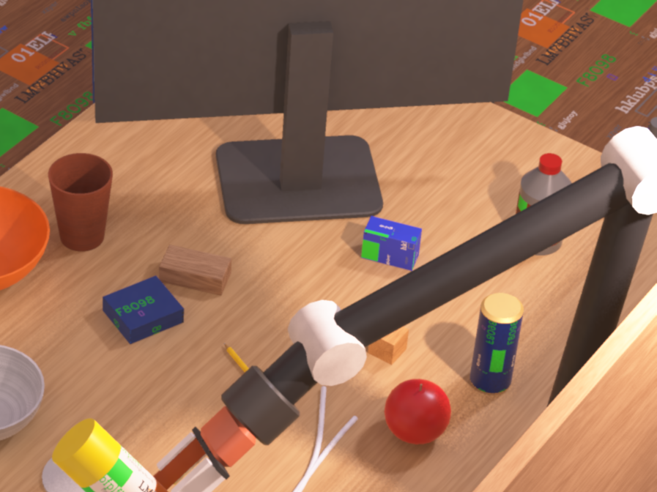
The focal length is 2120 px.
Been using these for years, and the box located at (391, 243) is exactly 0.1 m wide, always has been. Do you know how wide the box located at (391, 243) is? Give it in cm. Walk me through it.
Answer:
Actual size ≈ 10.0 cm (as stated)
No estimate is needed, so the answer is 10.0 cm.
